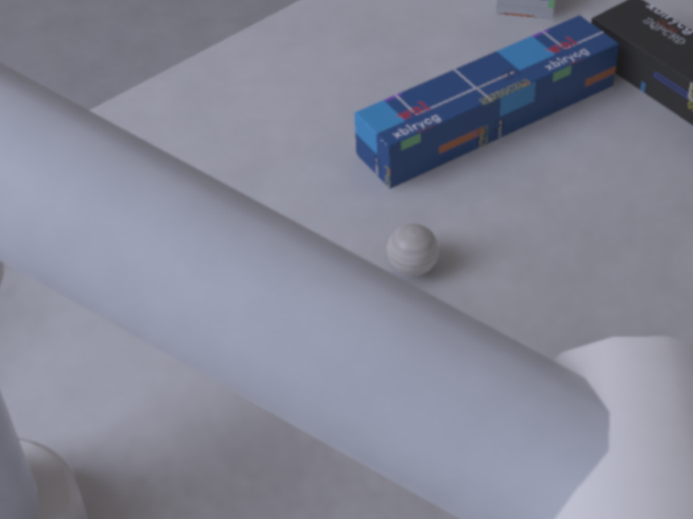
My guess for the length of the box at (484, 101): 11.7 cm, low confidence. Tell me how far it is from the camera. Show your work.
True size ~ 20.4 cm
Edges: (359, 156), (612, 40)
Size in the image = sqrt((612 - 359)**2 + (156 - 40)**2) = 278 px
Focal length ~ 1270 px
Depth = focal length * true size / size in the image = 1270 * 20.4 / 278 = 93.2 cm
